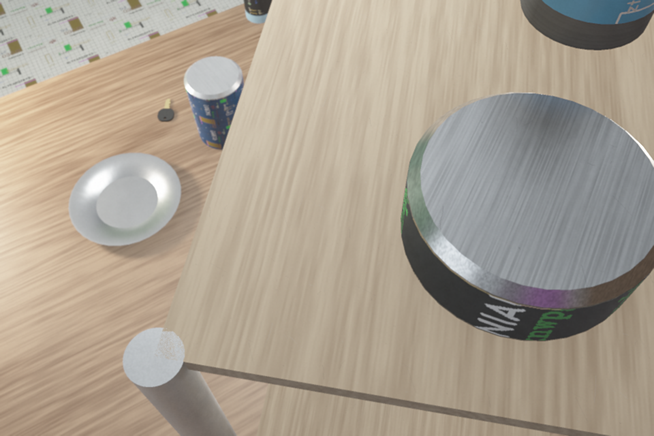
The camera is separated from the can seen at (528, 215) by 0.2 metres.
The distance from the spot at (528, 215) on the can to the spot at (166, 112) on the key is 0.79 metres.
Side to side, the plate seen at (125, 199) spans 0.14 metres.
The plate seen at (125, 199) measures 0.14 metres across.
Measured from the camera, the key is 0.9 metres away.
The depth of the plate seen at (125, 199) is 0.82 metres.
